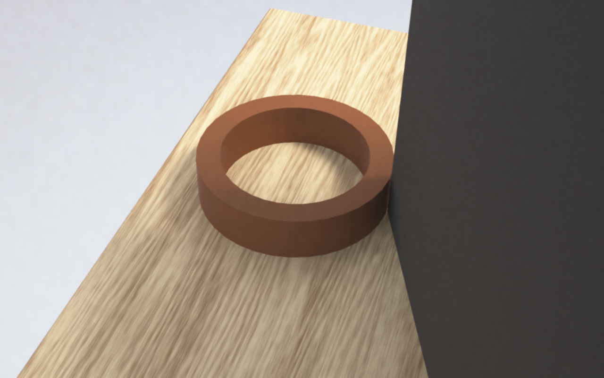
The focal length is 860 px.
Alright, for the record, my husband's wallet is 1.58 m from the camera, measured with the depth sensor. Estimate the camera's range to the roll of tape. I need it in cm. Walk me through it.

True size ≈ 9.5 cm
Edge pixels: (197, 176), (390, 176)
Apparent size = 390 - 197 = 193 px
Distance = focal length × true size / apparent size = 860 × 9.5 / 193 = 42.3 cm
